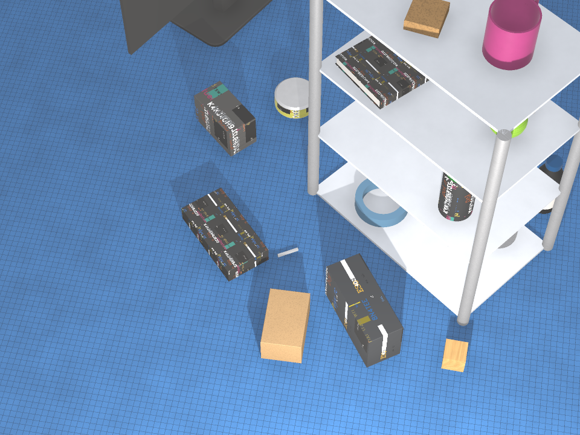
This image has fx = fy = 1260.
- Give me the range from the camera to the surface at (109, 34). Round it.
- approximately 2.7 m
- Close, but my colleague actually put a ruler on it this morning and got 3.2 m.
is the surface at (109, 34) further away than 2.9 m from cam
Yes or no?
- yes
